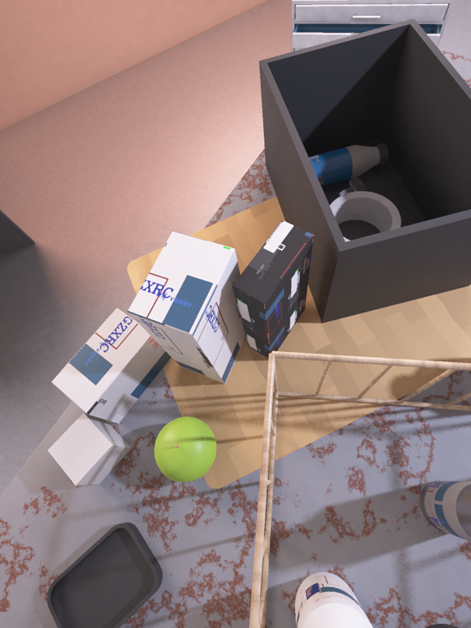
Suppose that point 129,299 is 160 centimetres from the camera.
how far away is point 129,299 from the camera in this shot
160 centimetres
